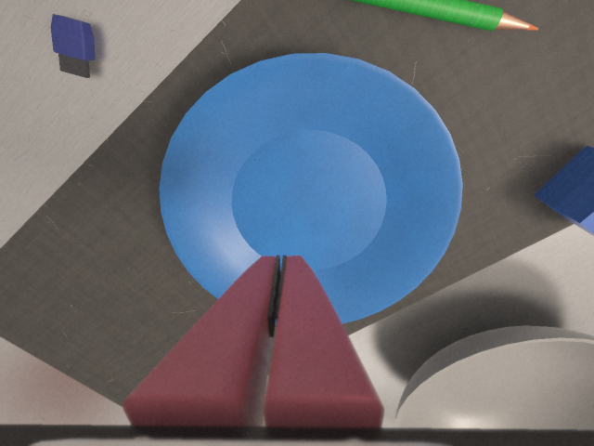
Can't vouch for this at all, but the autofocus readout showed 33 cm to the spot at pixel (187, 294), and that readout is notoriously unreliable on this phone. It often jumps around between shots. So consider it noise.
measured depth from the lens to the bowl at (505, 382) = 29 cm.
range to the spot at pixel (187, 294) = 25 cm.
